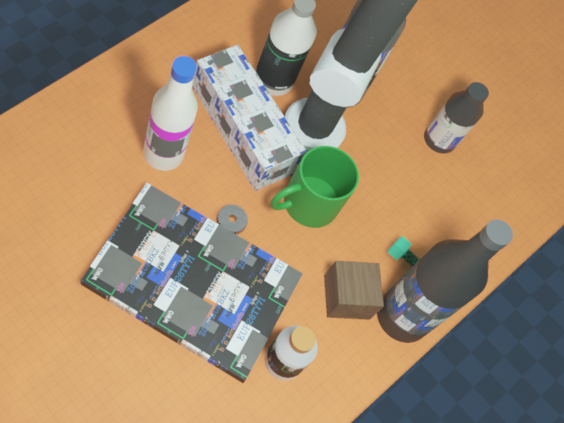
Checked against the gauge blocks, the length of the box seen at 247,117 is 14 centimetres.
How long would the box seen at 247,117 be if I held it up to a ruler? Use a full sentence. The span of the box seen at 247,117 along its longest direction is 14 centimetres.
